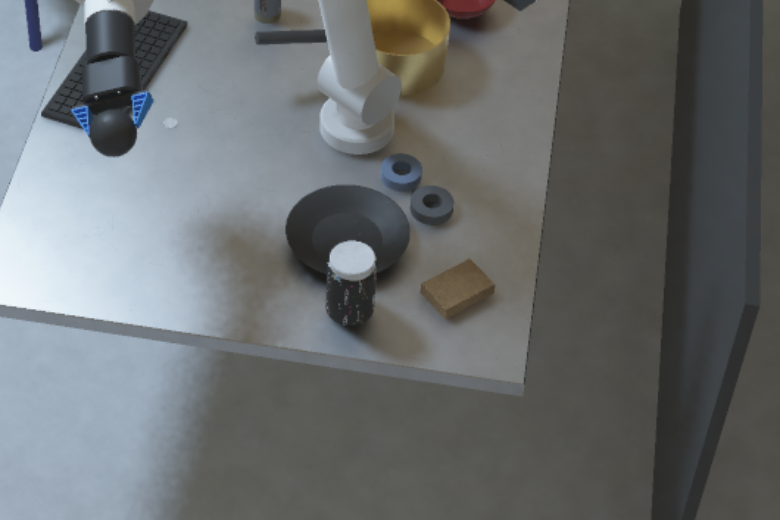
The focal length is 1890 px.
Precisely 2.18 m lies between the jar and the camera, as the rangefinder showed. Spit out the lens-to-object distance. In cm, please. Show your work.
Depth: about 218.0 cm (from the question)
Answer: 218.0 cm
